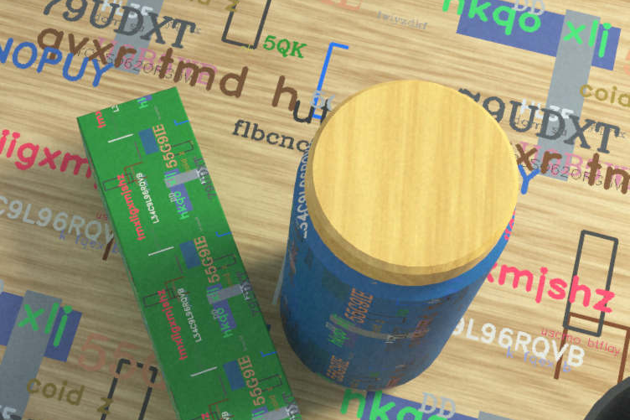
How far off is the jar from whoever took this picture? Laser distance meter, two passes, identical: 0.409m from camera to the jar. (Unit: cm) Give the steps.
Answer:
Depth = 40.9 cm (your figure)
There's nothing to calculate: the depth is 40.9 cm.
